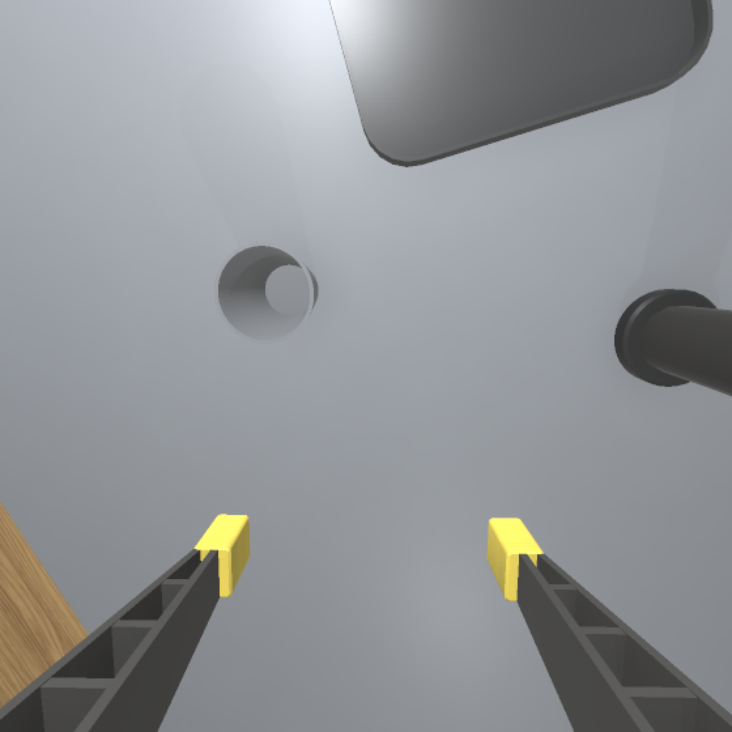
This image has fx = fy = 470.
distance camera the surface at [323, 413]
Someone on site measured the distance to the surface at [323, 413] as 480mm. 480mm
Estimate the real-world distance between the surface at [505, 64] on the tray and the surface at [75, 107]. 393mm
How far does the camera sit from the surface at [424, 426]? 477mm
